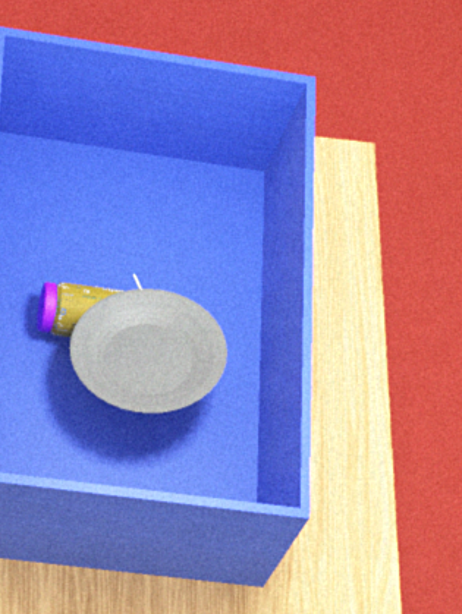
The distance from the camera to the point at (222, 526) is 2.83 meters.
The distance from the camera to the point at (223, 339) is 3.01 meters.
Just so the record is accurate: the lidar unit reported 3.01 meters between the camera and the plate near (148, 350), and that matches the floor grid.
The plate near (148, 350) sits 3.01 meters from the camera.
